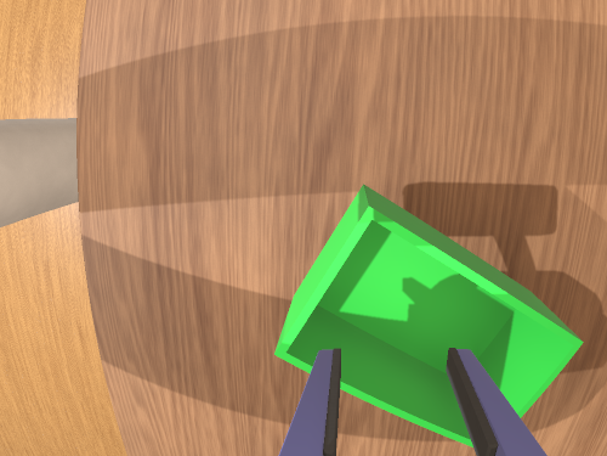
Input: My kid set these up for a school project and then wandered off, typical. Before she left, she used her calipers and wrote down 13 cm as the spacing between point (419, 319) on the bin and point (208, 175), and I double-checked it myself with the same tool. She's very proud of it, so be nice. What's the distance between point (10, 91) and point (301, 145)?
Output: 105.7 cm
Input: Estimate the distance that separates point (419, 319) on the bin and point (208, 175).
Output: 13 cm
